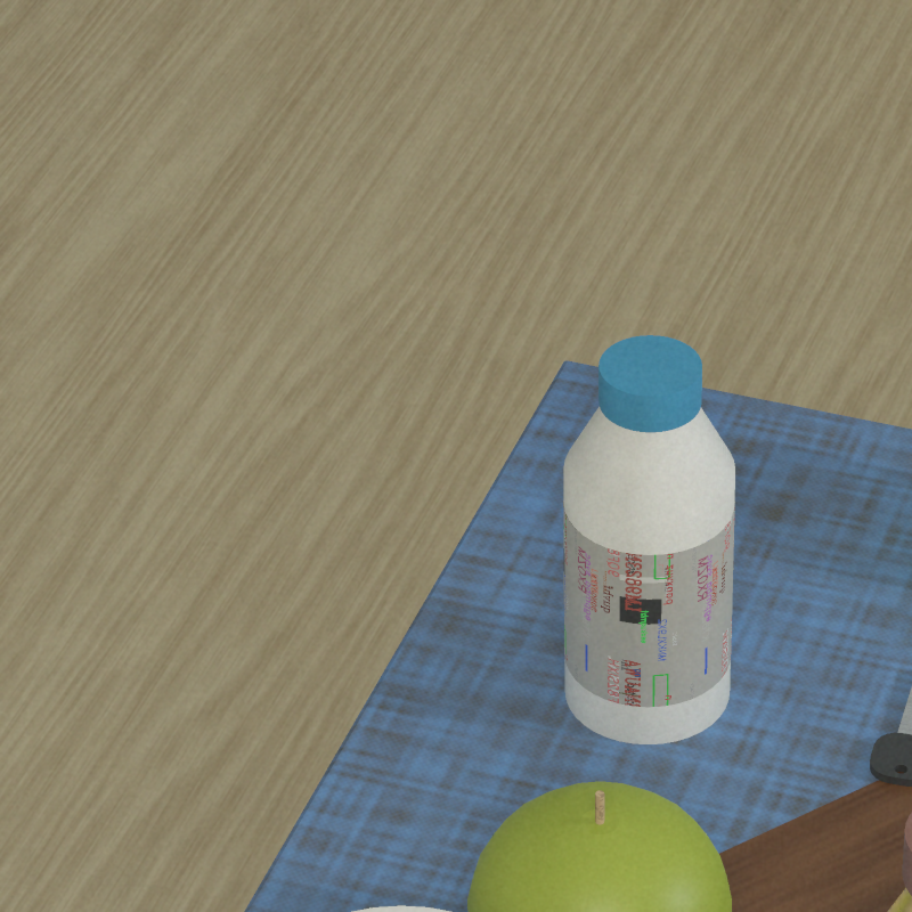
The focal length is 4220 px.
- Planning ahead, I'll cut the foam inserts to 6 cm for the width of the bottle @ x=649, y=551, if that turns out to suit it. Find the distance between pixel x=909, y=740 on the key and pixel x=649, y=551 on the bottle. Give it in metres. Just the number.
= 0.11
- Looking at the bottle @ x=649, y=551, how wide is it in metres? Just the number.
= 0.05
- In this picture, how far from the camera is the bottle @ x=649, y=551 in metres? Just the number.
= 1.23
